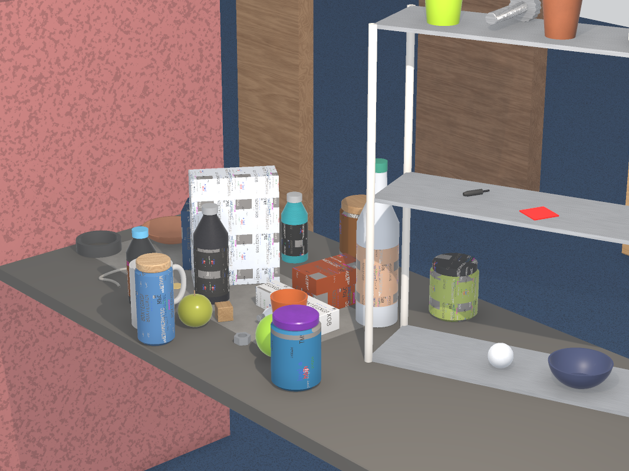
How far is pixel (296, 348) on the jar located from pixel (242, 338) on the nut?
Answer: 22 centimeters
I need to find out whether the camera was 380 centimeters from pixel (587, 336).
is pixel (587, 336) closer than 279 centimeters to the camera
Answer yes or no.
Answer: No
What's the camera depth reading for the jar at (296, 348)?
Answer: 241 centimeters
